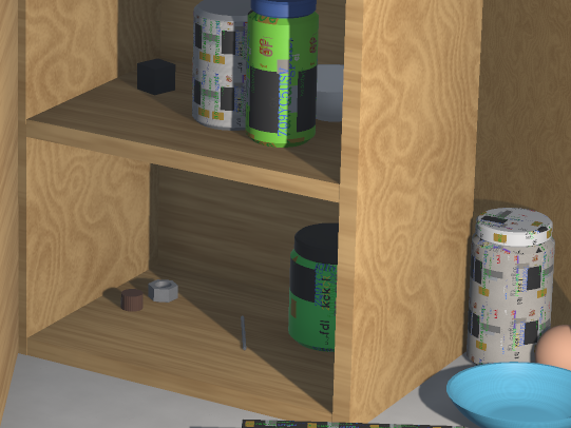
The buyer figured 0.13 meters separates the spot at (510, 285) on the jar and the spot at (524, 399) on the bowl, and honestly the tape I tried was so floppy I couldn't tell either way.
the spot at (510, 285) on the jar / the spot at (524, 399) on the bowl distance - 0.11 meters
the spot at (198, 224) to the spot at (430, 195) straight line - 0.34 meters
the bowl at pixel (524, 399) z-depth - 2.83 meters
